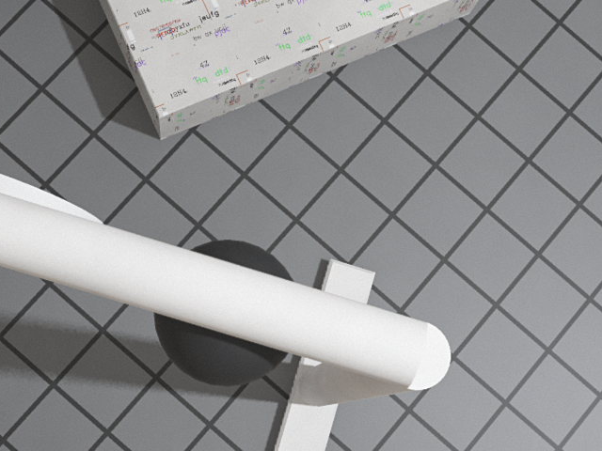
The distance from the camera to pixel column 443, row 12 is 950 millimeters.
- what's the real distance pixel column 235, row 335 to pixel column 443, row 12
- 500 millimeters
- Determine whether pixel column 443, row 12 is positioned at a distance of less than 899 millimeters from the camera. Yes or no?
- No
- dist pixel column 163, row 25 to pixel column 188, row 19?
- 19 millimeters
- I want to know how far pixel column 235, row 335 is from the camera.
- 521 millimeters
